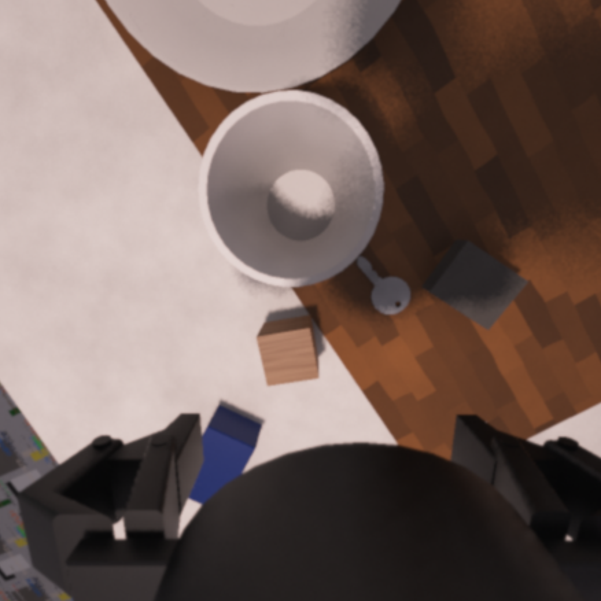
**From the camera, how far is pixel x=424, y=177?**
0.221 meters

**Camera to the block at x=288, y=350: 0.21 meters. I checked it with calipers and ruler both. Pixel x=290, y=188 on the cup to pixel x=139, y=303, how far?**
0.126 meters

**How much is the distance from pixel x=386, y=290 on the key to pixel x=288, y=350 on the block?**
0.073 meters

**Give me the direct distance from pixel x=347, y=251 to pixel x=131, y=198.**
0.16 meters

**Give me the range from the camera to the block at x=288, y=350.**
0.21 meters

